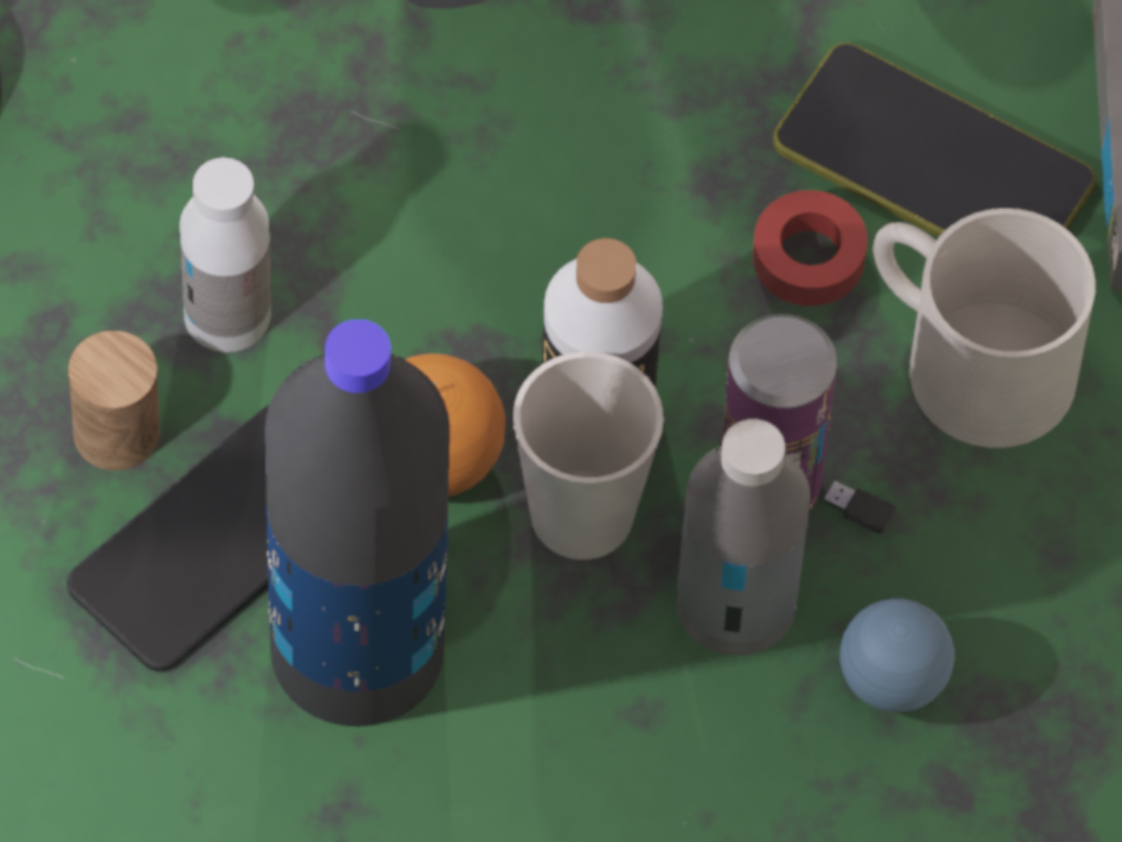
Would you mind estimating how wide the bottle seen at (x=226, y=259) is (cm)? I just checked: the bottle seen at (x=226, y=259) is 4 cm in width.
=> 4 cm
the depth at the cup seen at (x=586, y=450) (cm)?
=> 312 cm
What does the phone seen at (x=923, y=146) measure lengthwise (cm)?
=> 14 cm
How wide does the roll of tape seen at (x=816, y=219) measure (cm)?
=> 5 cm
